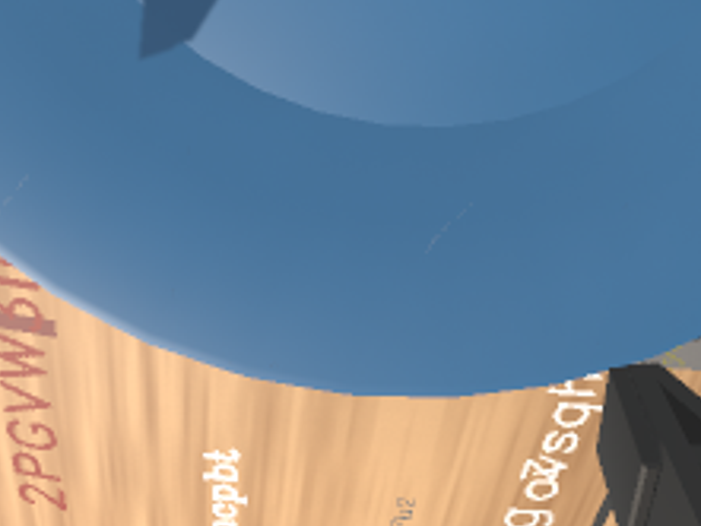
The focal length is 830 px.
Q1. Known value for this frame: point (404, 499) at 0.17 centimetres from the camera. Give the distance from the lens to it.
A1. Roughly 20.5 centimetres. The 0.17 centimetres figure must have the wrong number or unit.

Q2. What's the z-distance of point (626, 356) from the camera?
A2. 15.3 centimetres

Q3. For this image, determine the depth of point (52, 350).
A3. 18.3 centimetres

